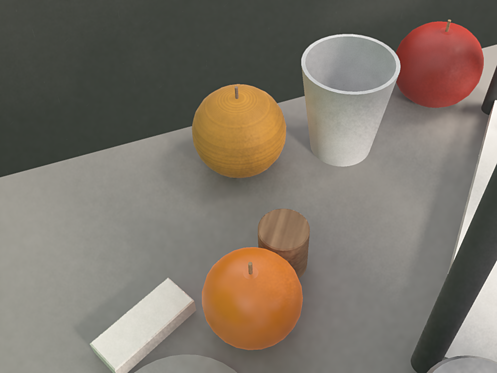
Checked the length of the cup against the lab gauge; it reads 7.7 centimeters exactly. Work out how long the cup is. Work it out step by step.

True size = 7.7 cm (as stated)
No estimate is needed, so the answer is 7.7 cm.
